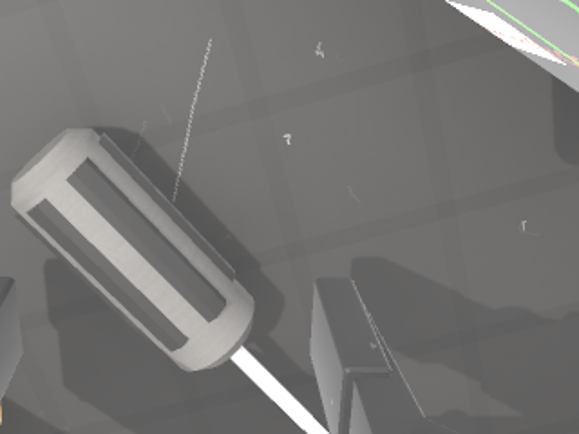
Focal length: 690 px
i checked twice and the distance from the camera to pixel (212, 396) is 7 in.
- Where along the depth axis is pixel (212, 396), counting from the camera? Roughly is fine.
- 7 in
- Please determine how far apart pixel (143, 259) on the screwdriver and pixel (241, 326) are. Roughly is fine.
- 1 in
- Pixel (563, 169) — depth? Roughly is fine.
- 7 in
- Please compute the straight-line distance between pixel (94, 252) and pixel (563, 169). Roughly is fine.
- 4 in
